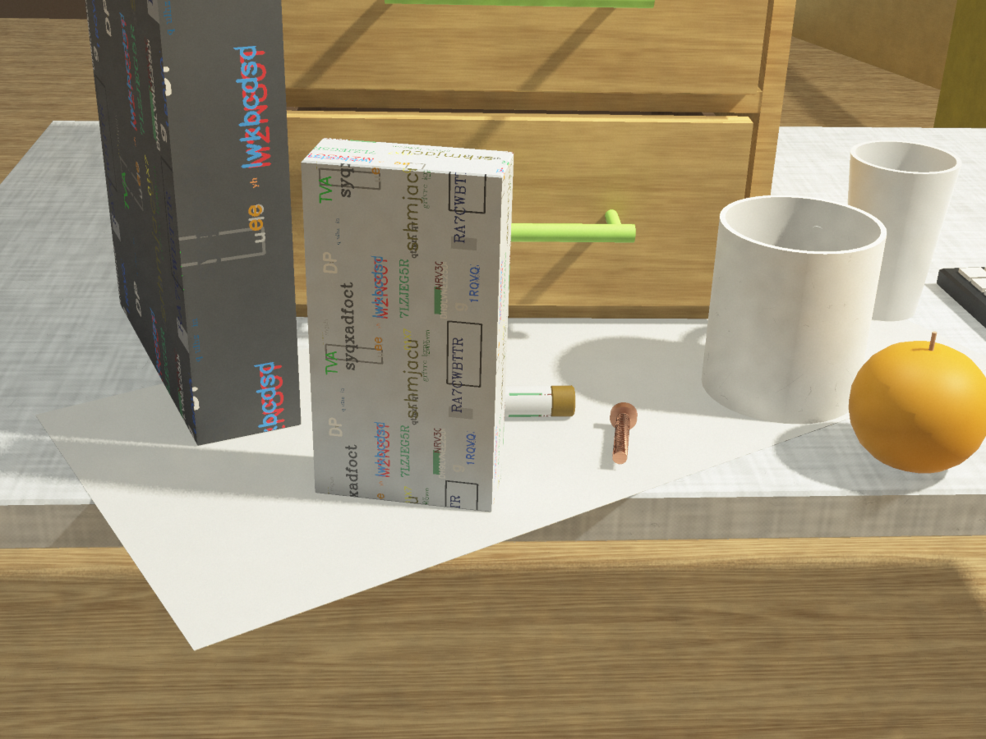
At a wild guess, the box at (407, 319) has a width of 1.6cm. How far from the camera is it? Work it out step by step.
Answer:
Real size: about 9.4 cm
Edges: (308, 321), (507, 328)
Size in pixels = sqrt((507 - 308)^2 + (328 - 321)^2) = 199 px
Focal length: about 1300 px
Depth = focal length * real size / size in pixels = 1300 * 9.4 / 199 = 61.4 cm
